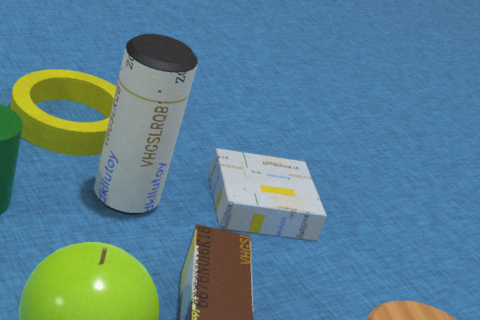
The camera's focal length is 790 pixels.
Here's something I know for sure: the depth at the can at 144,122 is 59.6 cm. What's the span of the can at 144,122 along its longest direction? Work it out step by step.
Depth ≈ 59.6 cm, as given
Opposite edges: (122, 213), (166, 36)
Span in pixels = √((166 − 122)² + (213 − 36)²) = 182 px
Real span = depth × span in pixels / focal length = 59.6 × 182 / 790 = 13.7 cm
